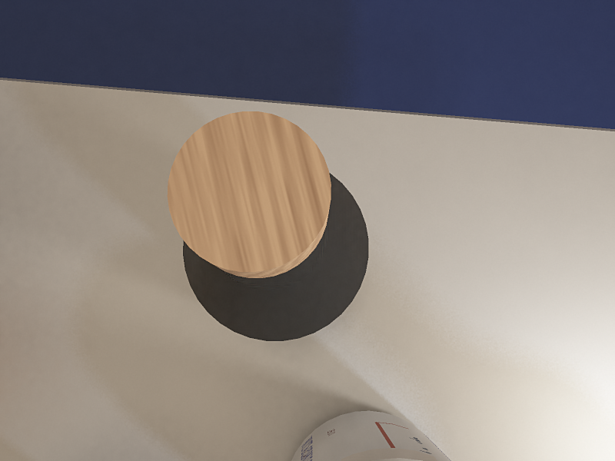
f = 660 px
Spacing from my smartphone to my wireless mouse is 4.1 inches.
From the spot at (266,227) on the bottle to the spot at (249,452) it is 10 inches.
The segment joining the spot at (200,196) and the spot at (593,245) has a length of 11 inches.
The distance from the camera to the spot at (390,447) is 9 inches.
